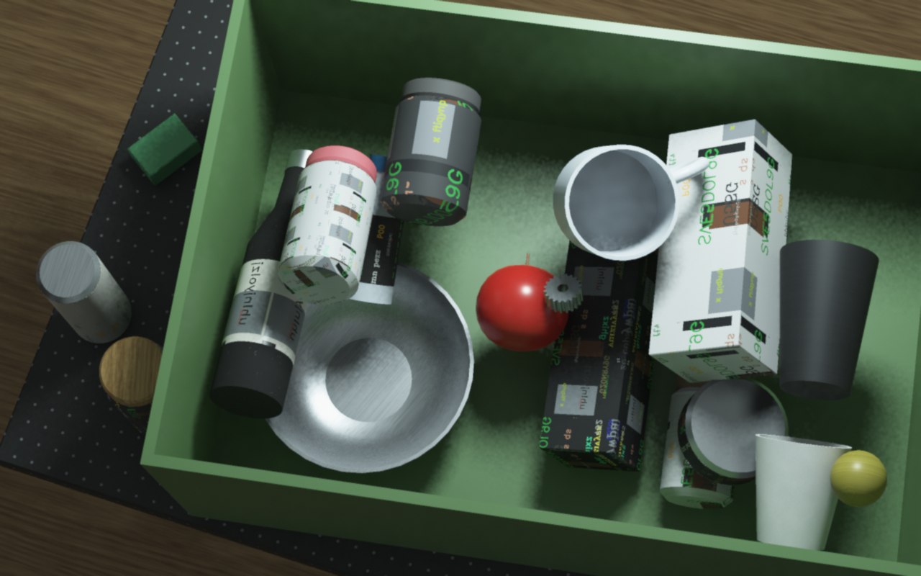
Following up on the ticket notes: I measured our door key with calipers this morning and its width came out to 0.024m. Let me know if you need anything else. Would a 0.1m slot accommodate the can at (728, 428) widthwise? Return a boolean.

True

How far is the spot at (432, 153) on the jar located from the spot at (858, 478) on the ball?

Around 0.42m

